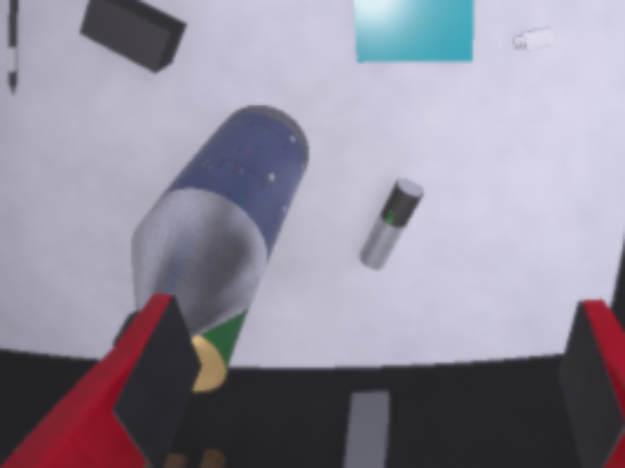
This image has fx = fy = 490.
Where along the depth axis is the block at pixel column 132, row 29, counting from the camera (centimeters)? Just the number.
28.3

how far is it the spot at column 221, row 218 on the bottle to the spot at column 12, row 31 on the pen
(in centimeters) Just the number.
26.5

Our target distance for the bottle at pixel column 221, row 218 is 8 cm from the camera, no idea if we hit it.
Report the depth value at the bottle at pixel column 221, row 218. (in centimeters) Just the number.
22.2

